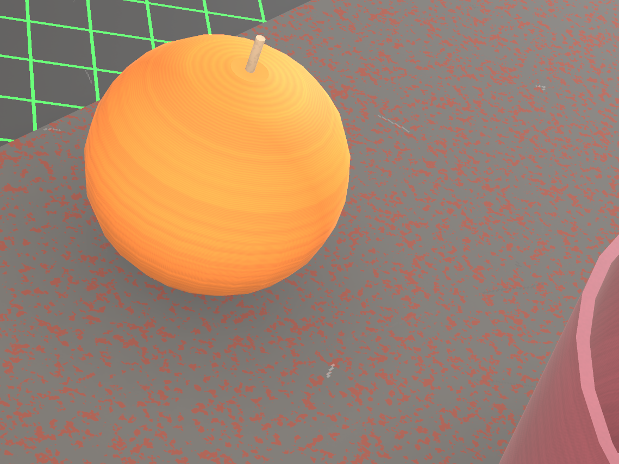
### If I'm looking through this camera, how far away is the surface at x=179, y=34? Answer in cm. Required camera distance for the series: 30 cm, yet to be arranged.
60.8 cm

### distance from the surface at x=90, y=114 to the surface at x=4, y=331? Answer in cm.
9.7 cm

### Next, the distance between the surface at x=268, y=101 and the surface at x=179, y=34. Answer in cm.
13.2 cm

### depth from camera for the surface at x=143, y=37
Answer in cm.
60.2 cm

